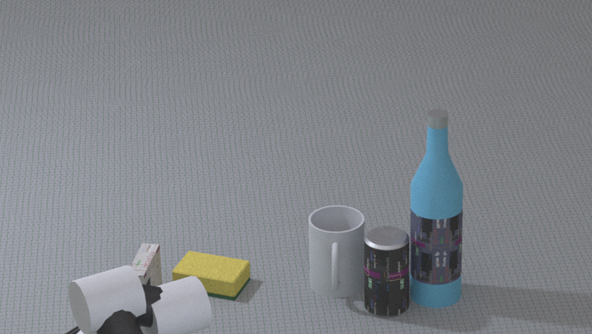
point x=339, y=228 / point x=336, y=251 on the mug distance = 0.1 metres.
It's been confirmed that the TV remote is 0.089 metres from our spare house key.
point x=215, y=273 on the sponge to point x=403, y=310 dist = 0.3 metres.
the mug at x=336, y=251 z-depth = 2.8 metres.
